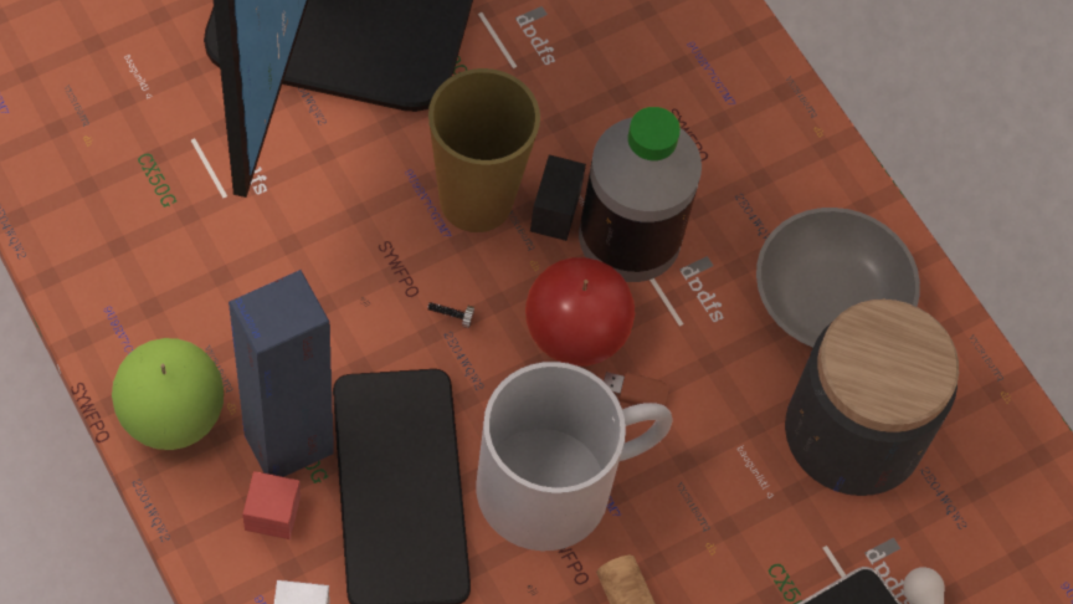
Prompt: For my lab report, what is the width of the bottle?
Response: About 0.06 meters.

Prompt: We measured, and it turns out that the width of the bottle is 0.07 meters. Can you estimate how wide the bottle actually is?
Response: 0.07 meters.

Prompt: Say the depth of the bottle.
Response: About 1.46 meters.

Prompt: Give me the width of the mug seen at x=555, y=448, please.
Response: About 0.1 meters.

